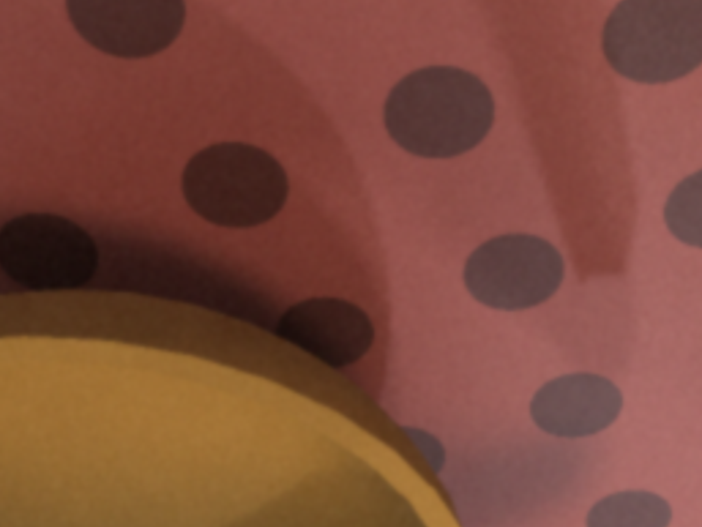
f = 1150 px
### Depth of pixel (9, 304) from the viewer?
The depth is 11.1 cm.

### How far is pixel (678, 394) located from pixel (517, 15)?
Around 5.8 cm, point to point.

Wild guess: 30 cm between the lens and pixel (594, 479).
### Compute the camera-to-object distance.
15.4 cm from the camera.

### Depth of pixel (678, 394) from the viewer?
It's about 14.4 cm away.

